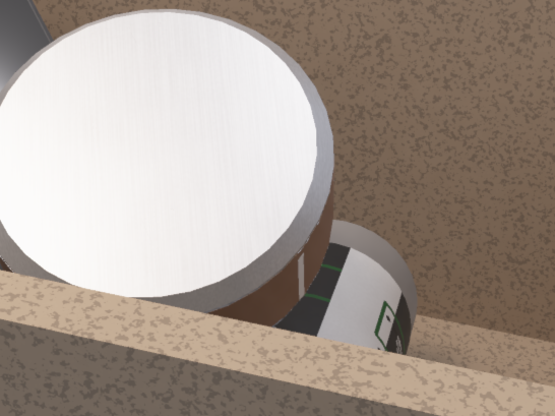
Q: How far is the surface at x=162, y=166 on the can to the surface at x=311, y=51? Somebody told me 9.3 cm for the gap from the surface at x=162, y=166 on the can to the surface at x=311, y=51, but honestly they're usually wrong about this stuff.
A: About 11.2 cm.
